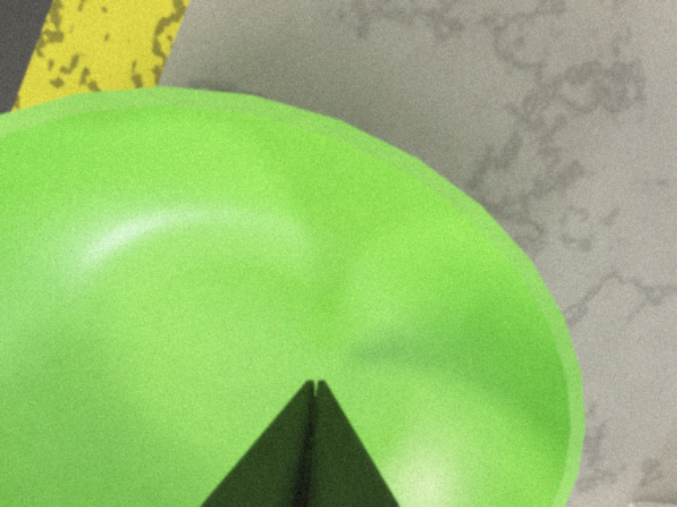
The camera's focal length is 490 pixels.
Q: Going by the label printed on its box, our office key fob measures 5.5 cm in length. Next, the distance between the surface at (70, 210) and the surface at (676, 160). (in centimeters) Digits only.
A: 14.8
